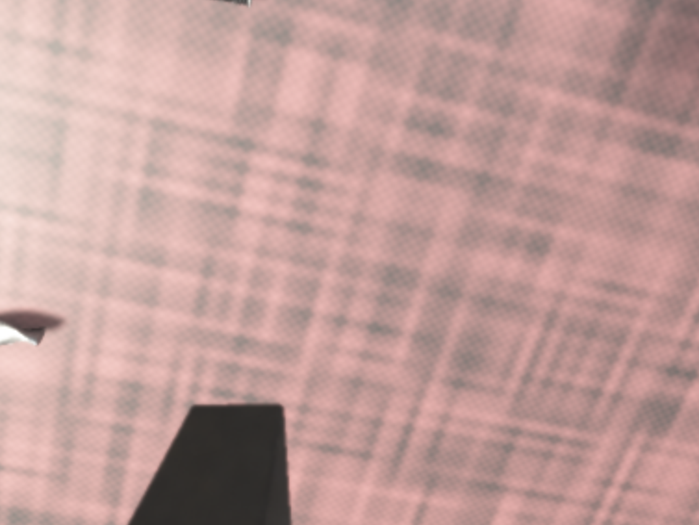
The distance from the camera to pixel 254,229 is 6 inches.
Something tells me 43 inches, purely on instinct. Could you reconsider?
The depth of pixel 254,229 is 6 inches.
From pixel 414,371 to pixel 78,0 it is 3 inches.
